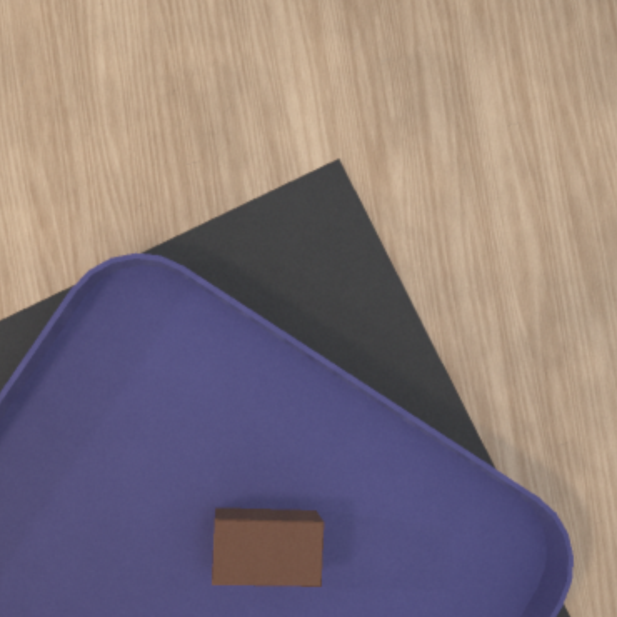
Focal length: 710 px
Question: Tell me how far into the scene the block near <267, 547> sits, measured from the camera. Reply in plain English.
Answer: That's 12 in.

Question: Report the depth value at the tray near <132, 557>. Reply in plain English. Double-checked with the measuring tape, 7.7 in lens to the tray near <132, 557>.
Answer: That's given as 7.7 in.

